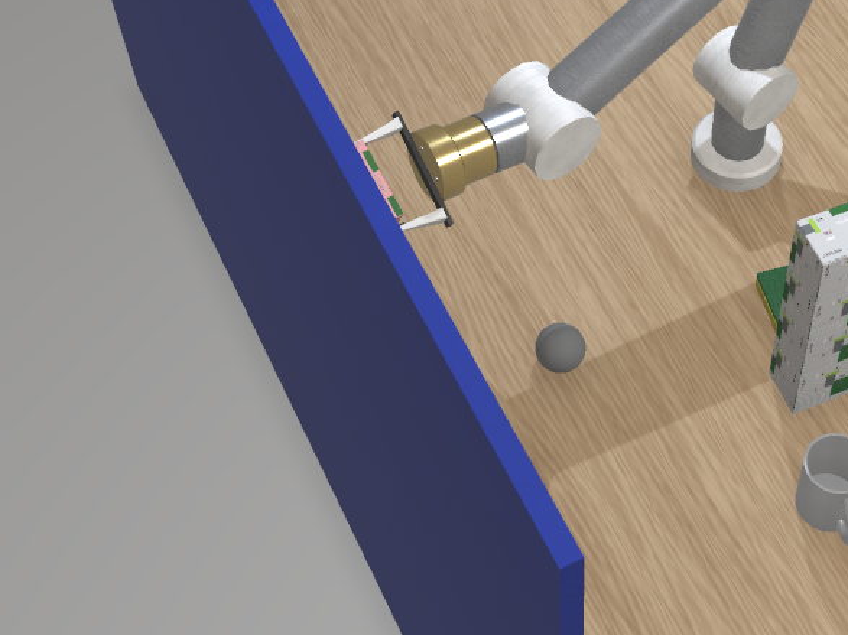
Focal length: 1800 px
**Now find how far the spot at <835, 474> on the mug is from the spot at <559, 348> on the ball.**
0.33 m

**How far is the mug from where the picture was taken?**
1.95 m

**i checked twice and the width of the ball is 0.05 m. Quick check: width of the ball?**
0.05 m

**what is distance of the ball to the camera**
1.82 m

